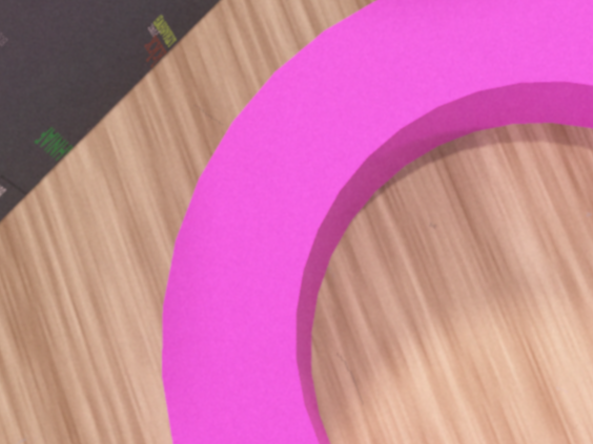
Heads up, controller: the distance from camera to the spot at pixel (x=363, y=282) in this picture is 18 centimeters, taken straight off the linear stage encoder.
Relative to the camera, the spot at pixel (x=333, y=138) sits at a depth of 16 centimeters.
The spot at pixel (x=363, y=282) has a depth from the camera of 18 centimeters.
